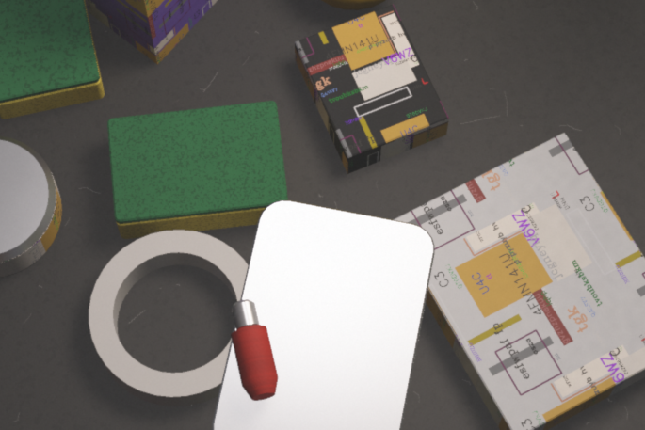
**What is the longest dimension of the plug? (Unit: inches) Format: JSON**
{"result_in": 1.8}

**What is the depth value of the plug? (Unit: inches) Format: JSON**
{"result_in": 31.5}

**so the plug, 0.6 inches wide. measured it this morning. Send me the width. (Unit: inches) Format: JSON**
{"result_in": 0.6}

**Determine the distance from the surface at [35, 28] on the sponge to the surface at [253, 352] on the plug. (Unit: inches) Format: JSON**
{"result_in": 15.7}

